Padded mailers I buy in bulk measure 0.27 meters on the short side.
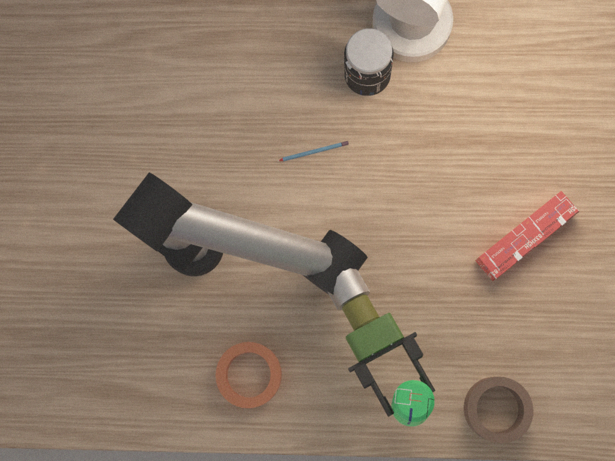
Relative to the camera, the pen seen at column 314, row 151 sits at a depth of 1.52 meters.
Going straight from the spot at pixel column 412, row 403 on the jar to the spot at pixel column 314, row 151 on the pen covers 0.49 meters.
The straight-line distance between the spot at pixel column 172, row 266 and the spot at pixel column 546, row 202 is 0.65 meters.
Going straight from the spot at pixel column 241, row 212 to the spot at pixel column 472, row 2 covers 0.57 meters.
